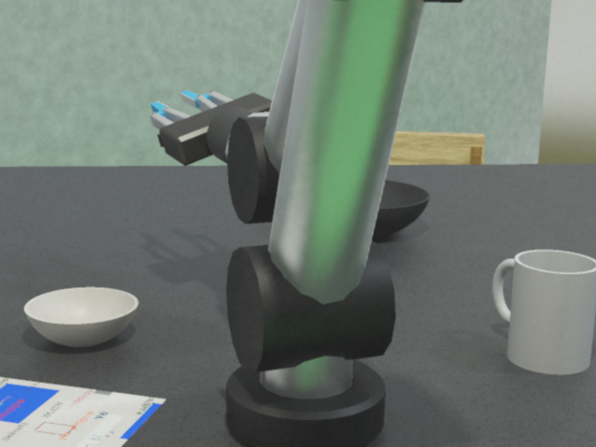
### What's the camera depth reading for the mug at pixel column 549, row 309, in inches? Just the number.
31.2

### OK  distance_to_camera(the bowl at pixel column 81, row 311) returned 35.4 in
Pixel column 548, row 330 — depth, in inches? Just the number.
31.4

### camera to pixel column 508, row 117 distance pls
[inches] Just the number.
224.6

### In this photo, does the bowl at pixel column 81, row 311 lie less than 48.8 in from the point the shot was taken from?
yes

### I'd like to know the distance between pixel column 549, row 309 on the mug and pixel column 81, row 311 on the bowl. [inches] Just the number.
16.9

